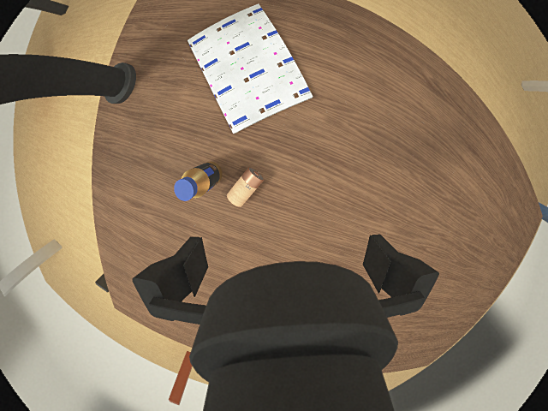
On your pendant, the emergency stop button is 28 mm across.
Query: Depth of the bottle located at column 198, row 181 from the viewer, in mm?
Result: Roughly 255 mm.
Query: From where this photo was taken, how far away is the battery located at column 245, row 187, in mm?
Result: Roughly 310 mm.
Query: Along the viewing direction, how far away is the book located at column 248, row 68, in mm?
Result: Roughly 261 mm.
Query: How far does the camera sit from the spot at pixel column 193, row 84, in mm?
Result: Roughly 282 mm.
